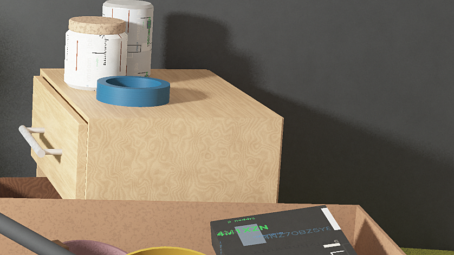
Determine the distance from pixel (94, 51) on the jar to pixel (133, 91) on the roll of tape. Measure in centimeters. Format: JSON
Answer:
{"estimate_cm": 12}
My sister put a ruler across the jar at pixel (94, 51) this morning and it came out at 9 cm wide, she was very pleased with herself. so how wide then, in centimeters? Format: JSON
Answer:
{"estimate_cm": 9}
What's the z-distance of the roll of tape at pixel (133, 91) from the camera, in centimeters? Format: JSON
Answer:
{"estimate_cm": 215}
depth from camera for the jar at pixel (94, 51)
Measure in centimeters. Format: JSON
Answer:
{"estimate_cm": 224}
